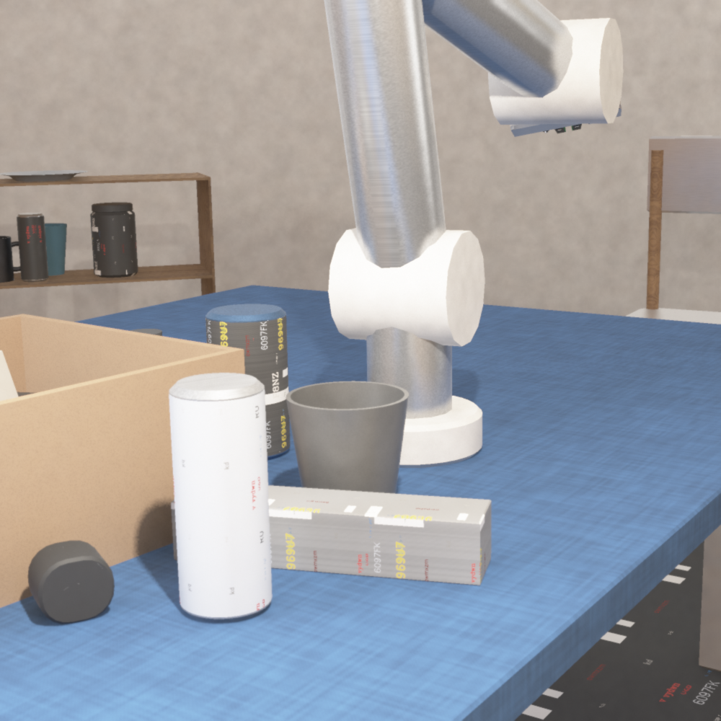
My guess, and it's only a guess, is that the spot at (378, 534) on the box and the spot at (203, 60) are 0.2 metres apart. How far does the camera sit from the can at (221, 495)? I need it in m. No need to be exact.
0.65 metres

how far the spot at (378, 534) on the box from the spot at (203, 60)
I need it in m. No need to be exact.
3.18 metres

